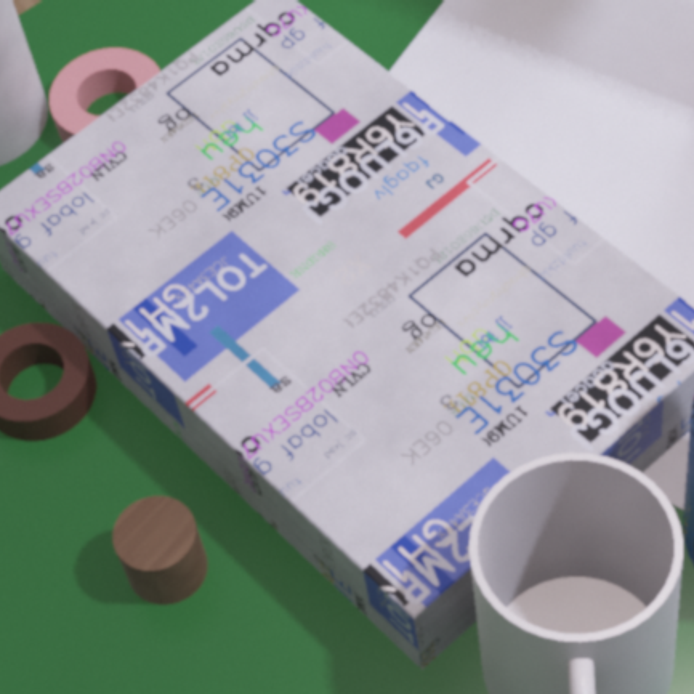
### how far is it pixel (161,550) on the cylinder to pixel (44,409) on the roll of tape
4.2in

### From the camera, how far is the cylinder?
35.6in

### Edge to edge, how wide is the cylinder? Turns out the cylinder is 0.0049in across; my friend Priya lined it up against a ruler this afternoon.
It looks closer to 1.4in, so I'd double-check that 0.0049in.

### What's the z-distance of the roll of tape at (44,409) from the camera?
38.2in

